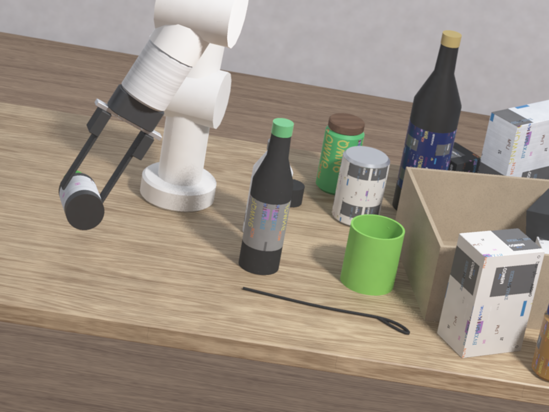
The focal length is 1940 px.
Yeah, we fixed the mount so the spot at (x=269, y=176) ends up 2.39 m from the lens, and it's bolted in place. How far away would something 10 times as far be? 23.9 m
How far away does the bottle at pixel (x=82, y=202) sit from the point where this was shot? around 2.09 m
